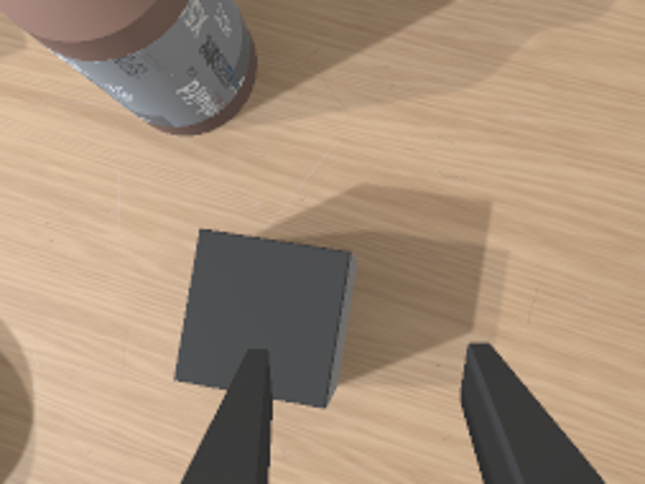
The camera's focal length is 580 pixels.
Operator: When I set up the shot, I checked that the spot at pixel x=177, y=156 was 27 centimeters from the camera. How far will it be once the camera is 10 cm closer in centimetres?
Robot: It works out to 17 cm.
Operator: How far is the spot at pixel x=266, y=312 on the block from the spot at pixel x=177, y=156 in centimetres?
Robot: I get 10.5 cm.
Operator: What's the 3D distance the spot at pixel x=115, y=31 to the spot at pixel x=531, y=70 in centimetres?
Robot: It comes to 17.5 cm.
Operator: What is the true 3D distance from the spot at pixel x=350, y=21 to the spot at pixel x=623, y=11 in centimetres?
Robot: I get 11.7 cm.
